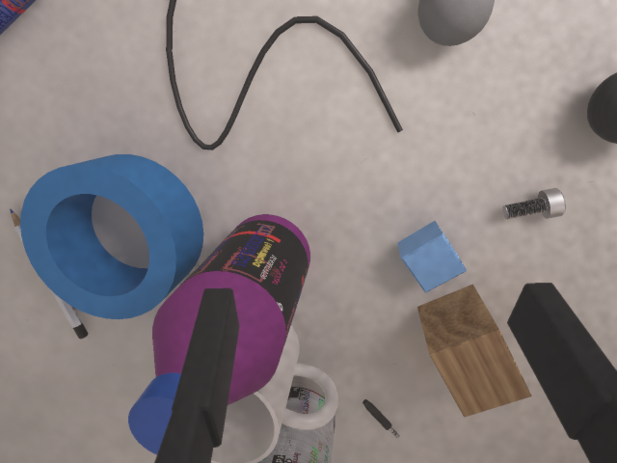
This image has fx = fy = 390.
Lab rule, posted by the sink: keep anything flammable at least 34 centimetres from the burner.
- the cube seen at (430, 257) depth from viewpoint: 25.4 centimetres
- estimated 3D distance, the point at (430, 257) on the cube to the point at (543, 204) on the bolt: 8 centimetres
